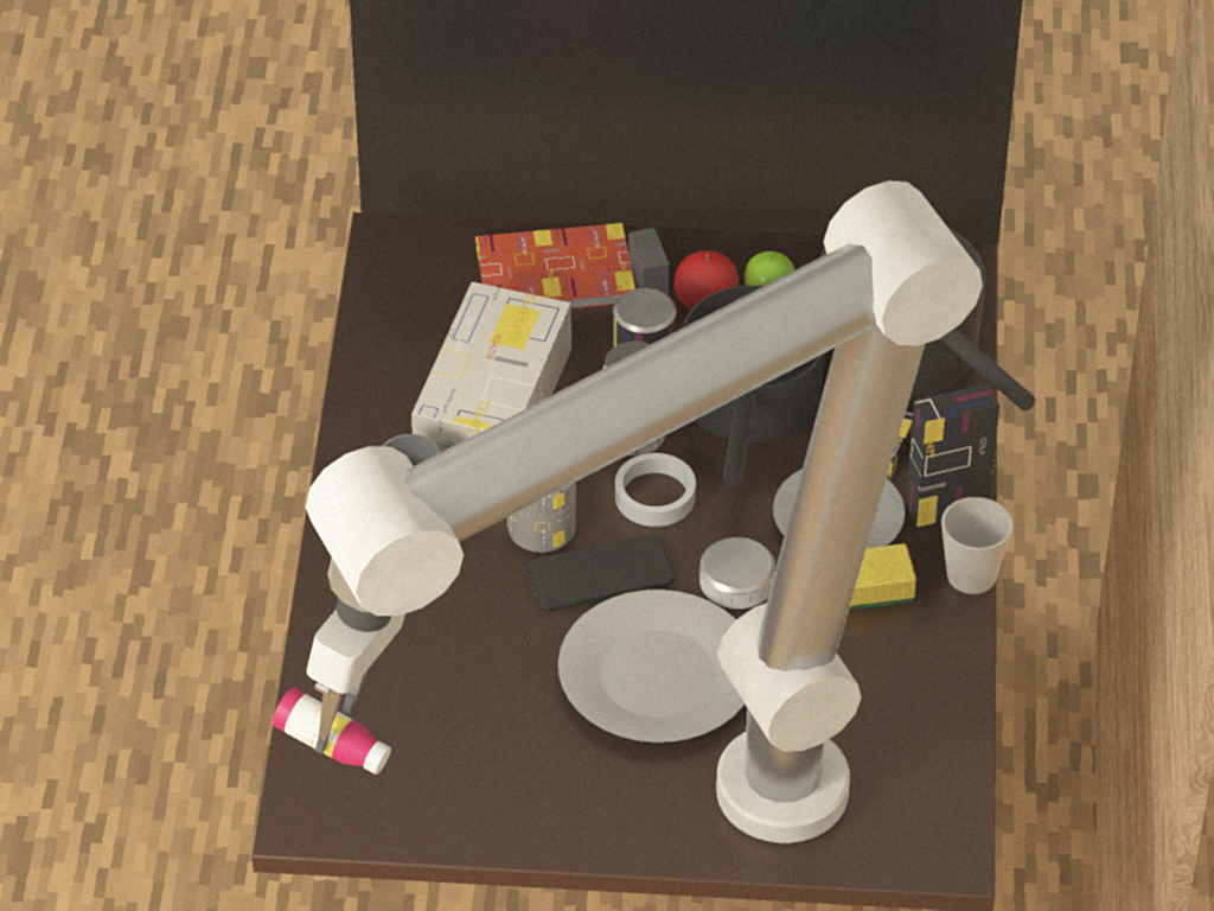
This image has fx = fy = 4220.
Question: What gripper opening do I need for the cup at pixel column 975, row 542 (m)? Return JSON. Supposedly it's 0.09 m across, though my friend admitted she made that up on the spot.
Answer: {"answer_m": 0.07}

